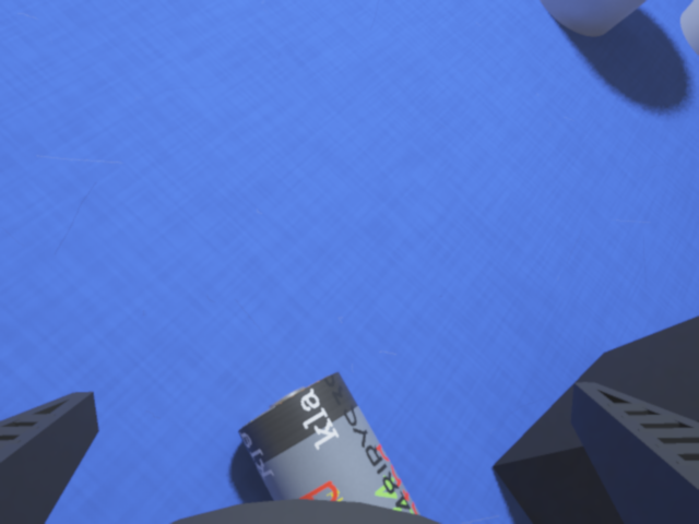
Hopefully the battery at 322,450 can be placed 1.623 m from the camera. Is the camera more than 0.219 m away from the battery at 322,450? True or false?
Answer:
false
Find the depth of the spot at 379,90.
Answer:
approx. 0.263 m
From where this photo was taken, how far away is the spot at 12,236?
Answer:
approx. 0.179 m
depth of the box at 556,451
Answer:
approx. 0.18 m
